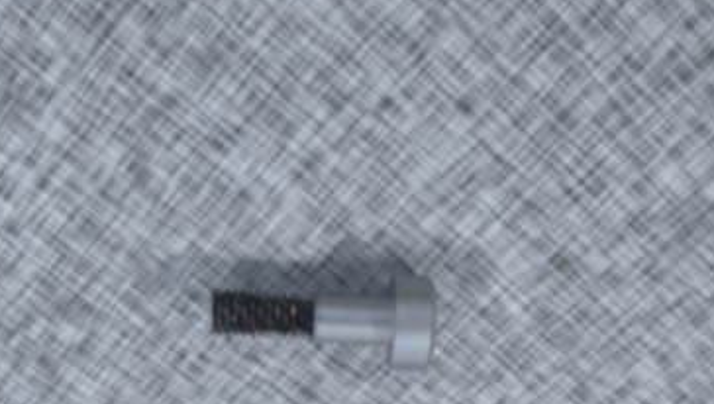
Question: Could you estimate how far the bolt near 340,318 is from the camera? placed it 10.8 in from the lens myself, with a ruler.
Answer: 10.8 in

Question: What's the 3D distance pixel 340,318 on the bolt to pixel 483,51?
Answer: 4 in

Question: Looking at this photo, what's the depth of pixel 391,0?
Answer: 10.7 in

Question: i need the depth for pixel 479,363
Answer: 12.2 in

